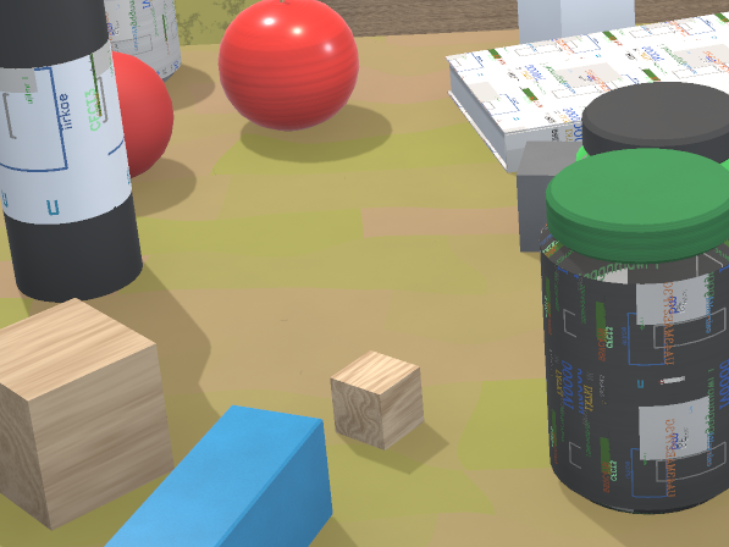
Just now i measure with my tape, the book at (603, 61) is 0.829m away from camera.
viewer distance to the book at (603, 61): 0.829m
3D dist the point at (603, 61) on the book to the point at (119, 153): 0.239m
